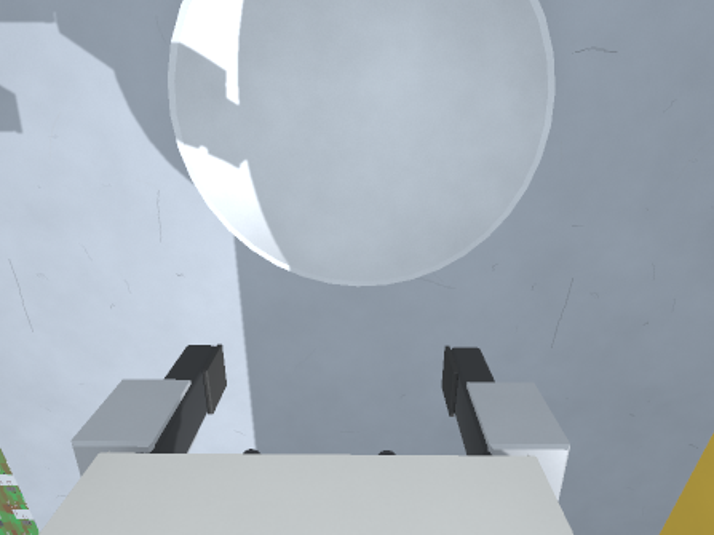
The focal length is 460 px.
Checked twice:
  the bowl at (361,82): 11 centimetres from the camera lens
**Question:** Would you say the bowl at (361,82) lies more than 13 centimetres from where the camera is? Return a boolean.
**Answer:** False

